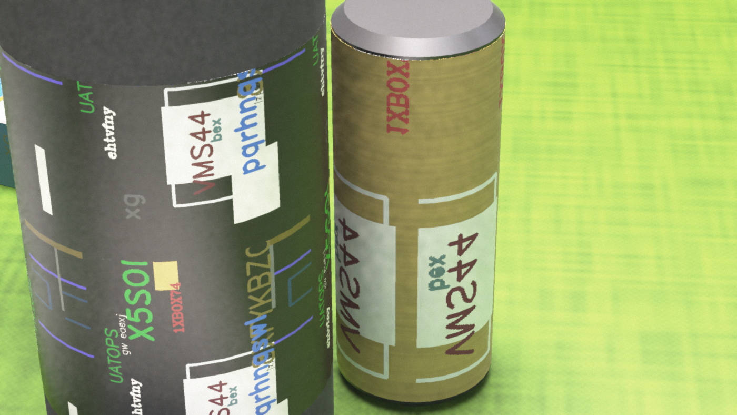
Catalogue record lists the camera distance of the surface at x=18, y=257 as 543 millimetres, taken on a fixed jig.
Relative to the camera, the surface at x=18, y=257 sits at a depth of 543 millimetres.
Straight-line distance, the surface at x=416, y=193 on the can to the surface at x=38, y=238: 105 millimetres.
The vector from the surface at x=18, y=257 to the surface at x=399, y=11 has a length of 188 millimetres.
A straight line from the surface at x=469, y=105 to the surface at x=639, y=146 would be 204 millimetres long.
